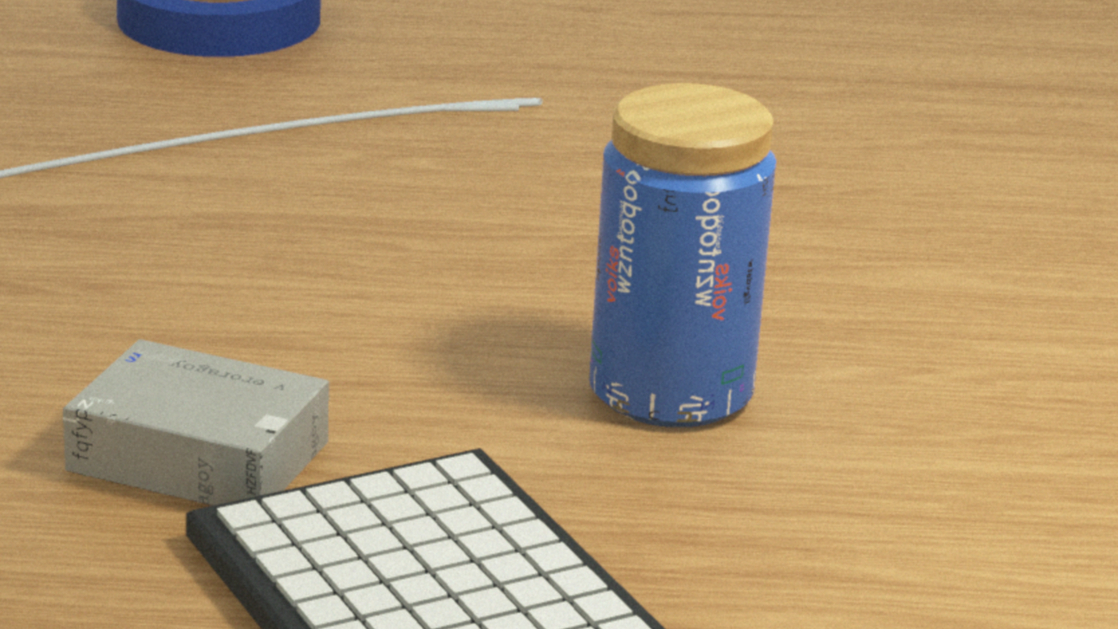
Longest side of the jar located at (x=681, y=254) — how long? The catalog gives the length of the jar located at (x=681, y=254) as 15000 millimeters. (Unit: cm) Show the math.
15000 millimeters can't be right, so I'll go by the picture.
Depth ≈ 122.7 cm
Edges: (664, 425), (696, 84)
Size in pixels = √((696 − 664)² + (425 − 84)²) = 342 px
Focal length ≈ 2960 px
True size = depth × size in pixels ÷ focal length = 122.7 × 342 ÷ 2960 = 14.2 cm
